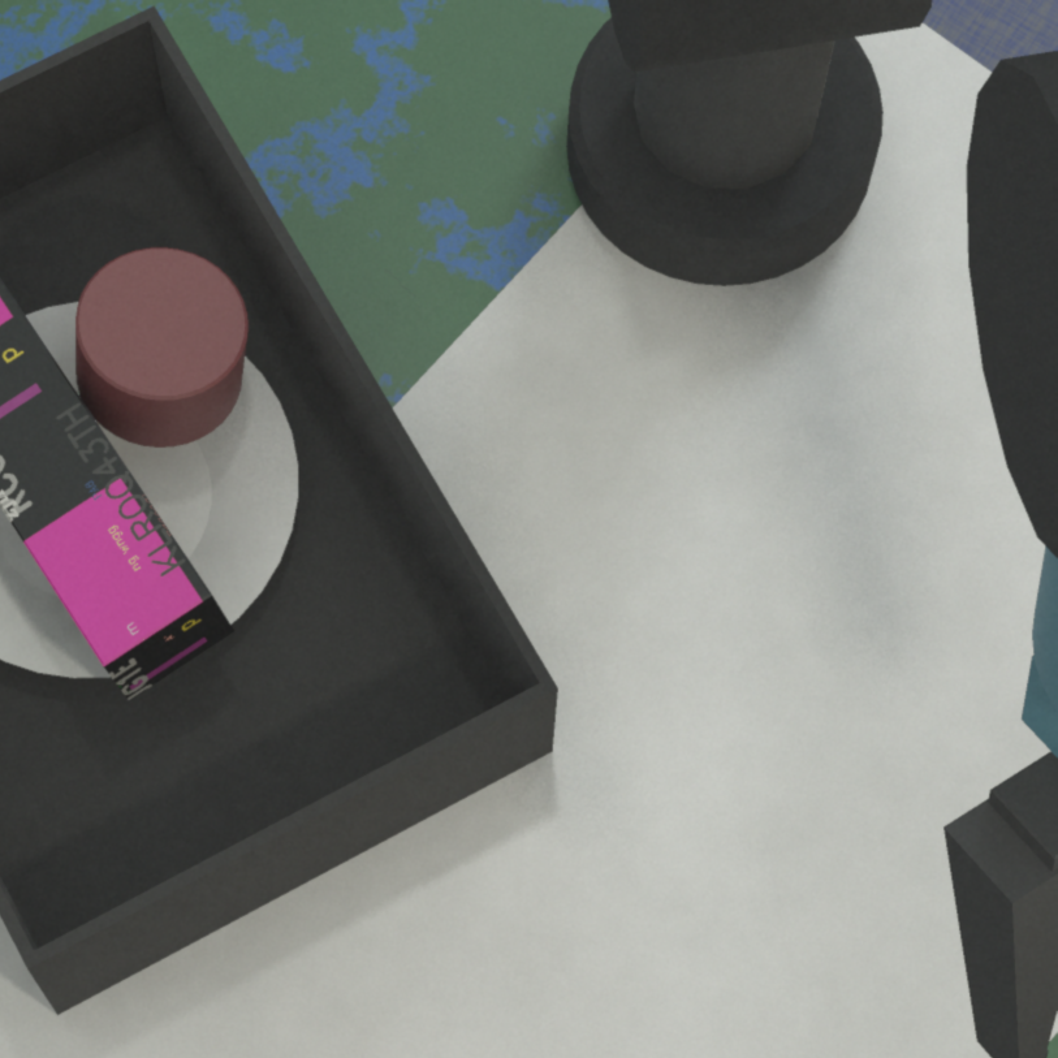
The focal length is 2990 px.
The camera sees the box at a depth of 1.051 m.
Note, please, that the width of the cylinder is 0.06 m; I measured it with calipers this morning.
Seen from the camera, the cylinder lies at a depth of 1.064 m.
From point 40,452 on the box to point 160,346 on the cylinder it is 0.057 m.
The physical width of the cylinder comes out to 0.06 m.
